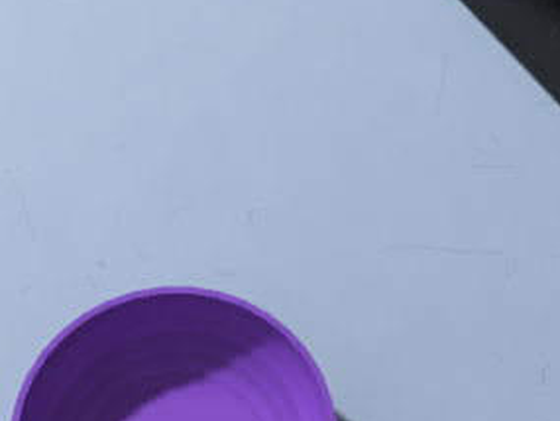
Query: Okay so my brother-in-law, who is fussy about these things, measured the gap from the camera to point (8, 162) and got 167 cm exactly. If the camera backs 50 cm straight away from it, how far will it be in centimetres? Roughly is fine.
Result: 217 cm
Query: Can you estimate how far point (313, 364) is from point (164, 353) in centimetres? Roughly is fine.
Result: approximately 8 cm
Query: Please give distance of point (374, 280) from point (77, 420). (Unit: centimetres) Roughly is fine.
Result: approximately 17 cm
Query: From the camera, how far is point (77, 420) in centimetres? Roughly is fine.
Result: approximately 161 cm
